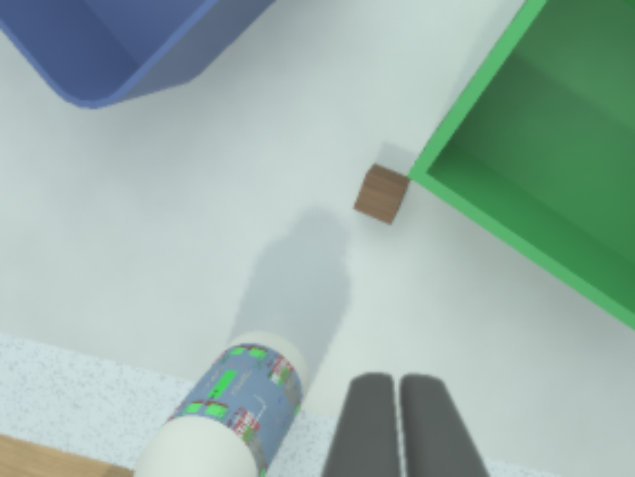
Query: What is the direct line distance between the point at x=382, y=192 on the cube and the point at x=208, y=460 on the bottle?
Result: ~140 millimeters
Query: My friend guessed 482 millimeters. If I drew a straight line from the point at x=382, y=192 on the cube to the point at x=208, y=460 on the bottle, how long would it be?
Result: ~140 millimeters
